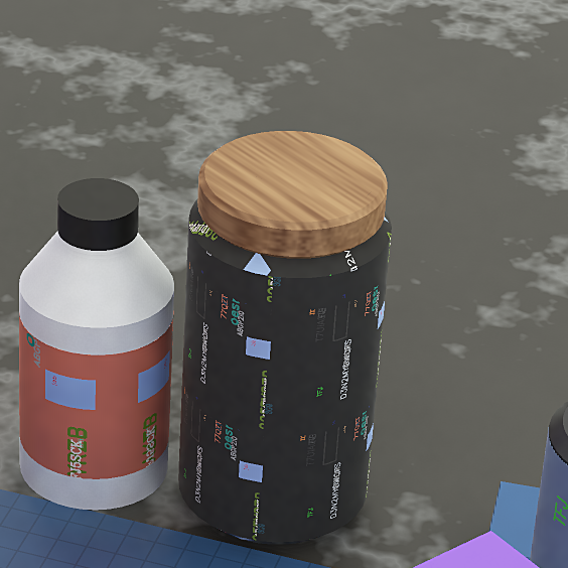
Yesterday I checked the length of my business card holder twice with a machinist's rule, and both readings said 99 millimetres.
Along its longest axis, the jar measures 156 millimetres.
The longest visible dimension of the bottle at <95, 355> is 130 millimetres.
